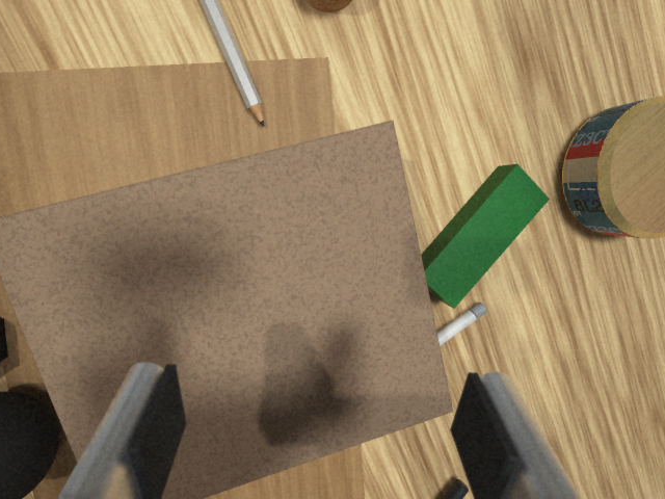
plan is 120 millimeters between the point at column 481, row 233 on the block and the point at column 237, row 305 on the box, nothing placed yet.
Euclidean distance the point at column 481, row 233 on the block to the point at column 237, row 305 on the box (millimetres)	157
